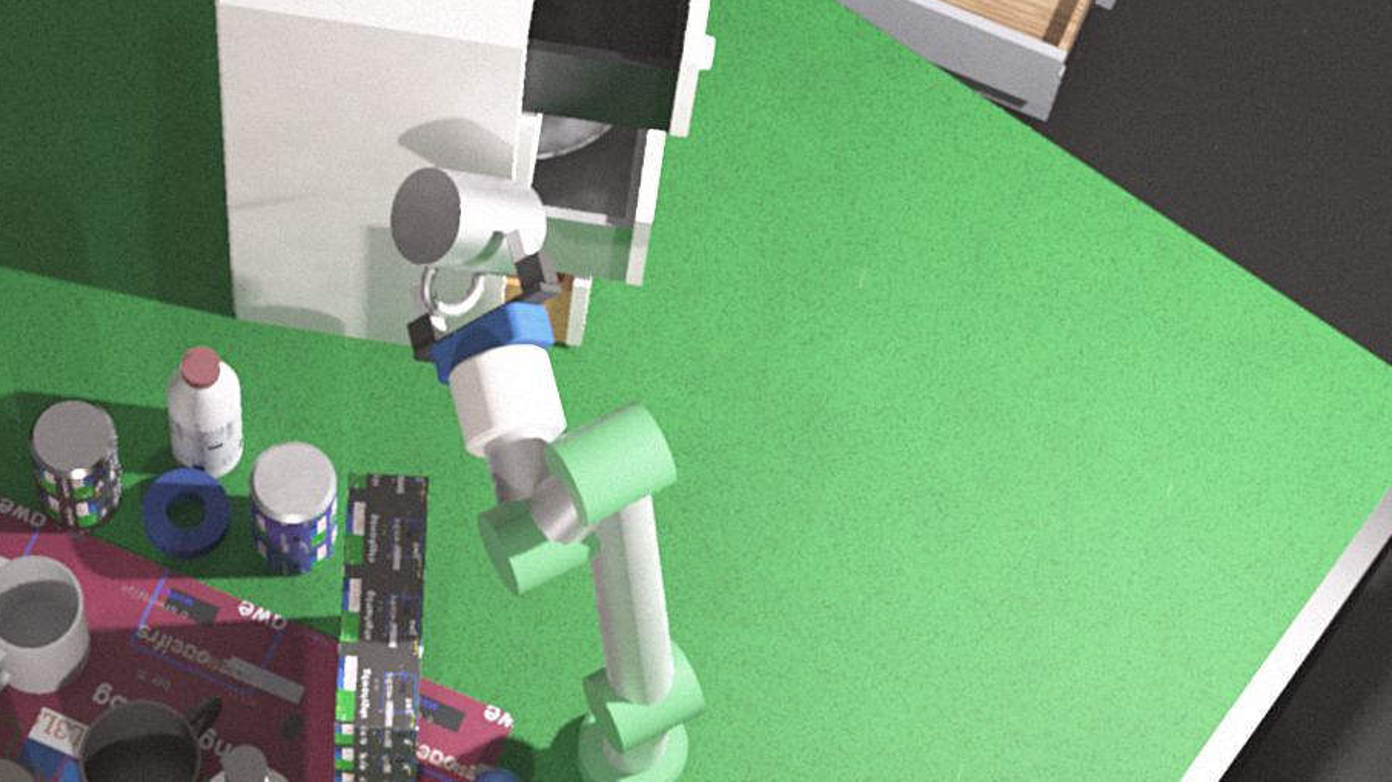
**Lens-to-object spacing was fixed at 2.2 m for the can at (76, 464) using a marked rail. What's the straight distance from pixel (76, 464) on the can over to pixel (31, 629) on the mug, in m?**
Approximately 0.11 m

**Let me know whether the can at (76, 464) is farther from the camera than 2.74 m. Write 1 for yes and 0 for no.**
0

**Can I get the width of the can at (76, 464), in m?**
Approximately 0.05 m

